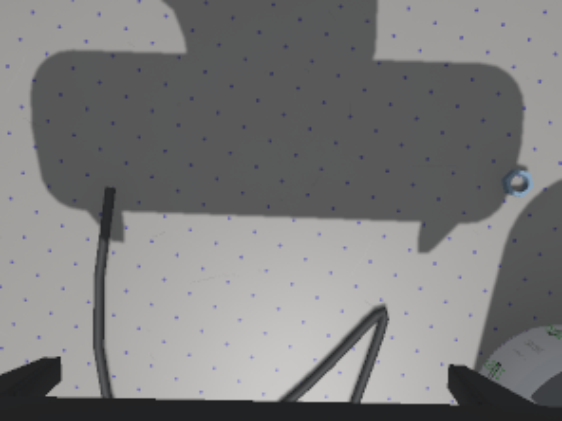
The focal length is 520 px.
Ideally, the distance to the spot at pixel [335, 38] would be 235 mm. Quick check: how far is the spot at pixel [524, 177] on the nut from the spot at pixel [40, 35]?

approx. 194 mm

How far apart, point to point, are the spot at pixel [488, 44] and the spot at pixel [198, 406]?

approx. 175 mm

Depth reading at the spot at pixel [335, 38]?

approx. 200 mm

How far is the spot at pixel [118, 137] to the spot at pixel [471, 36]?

approx. 141 mm

